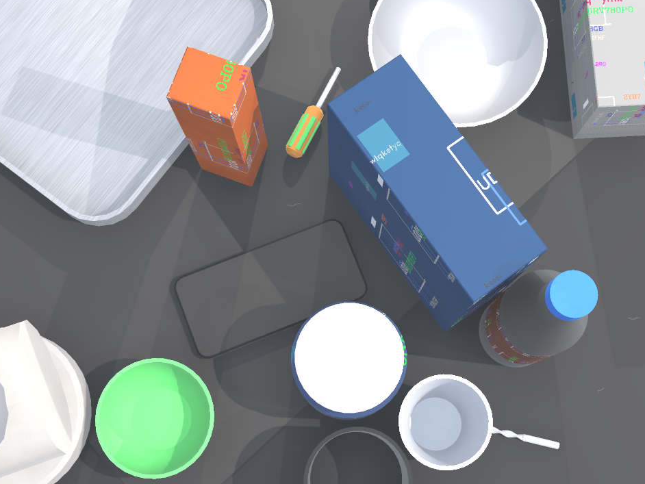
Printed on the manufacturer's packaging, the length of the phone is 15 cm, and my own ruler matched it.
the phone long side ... 15 cm.
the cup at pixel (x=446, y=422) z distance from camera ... 89 cm.
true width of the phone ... 7 cm.
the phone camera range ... 91 cm.
